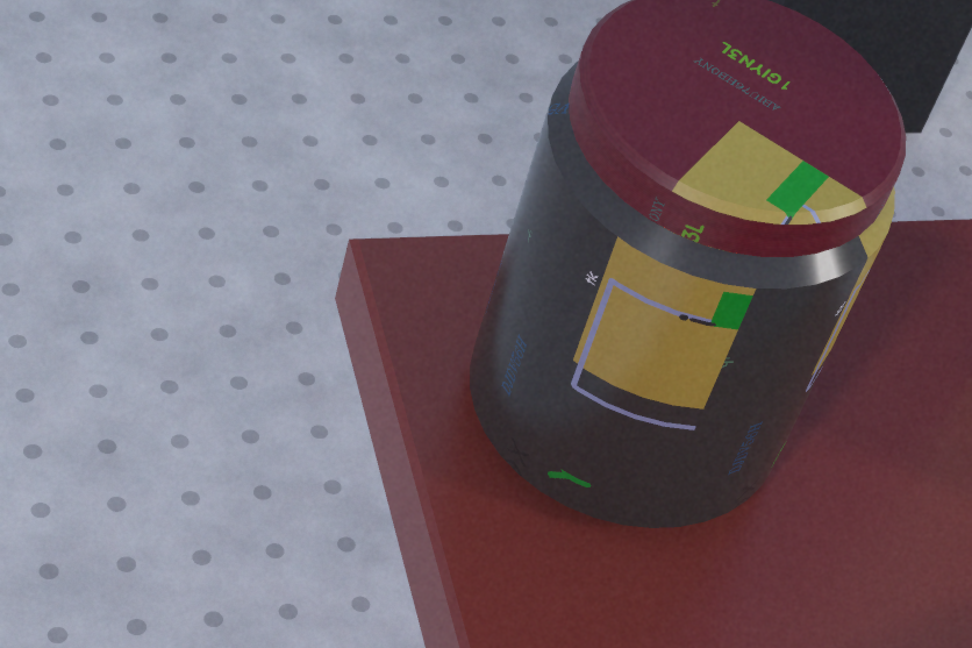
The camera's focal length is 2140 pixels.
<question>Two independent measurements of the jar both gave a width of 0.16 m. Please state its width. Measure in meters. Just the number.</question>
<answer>0.16</answer>
